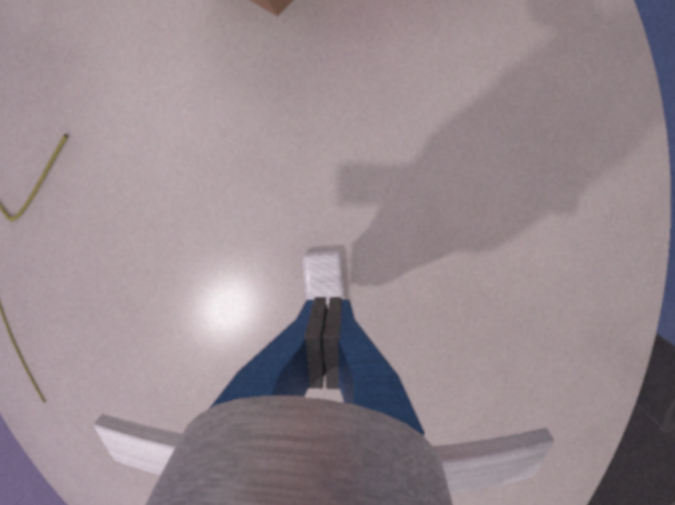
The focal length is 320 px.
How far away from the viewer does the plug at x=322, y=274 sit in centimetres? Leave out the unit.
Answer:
17.1
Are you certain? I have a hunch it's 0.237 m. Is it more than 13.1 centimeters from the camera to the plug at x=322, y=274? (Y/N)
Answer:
Y
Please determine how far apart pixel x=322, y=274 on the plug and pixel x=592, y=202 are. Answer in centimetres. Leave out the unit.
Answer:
17.7
